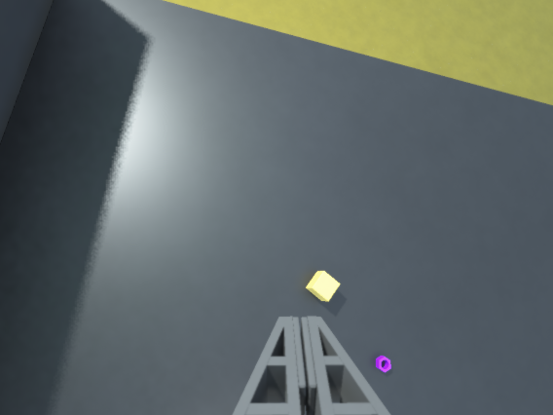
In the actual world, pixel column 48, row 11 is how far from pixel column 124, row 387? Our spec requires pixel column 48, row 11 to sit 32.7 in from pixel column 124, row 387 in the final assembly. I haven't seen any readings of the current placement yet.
19.5 in
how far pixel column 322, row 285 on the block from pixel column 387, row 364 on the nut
5.3 in
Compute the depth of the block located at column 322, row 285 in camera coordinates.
16.4 in
